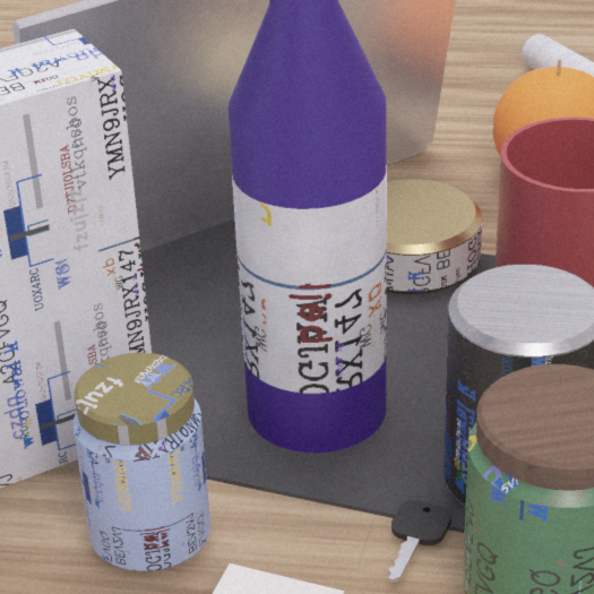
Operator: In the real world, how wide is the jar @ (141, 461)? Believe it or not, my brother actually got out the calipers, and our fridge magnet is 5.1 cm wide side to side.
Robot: It's about 5.9 cm across.
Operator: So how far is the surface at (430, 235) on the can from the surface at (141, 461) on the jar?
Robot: Roughly 29.1 cm.
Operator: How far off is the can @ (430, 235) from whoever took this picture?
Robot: Its depth is about 93.7 cm.
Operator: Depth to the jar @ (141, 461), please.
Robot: It's about 72.9 cm away.
